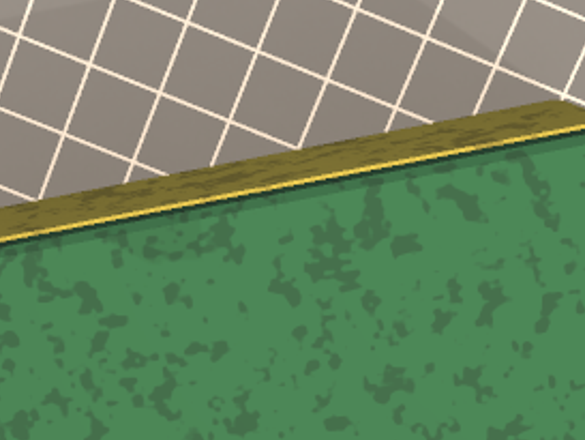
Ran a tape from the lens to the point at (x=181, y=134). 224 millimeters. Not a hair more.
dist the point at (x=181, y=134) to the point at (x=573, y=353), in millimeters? 84 millimeters
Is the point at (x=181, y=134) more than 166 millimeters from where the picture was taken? yes
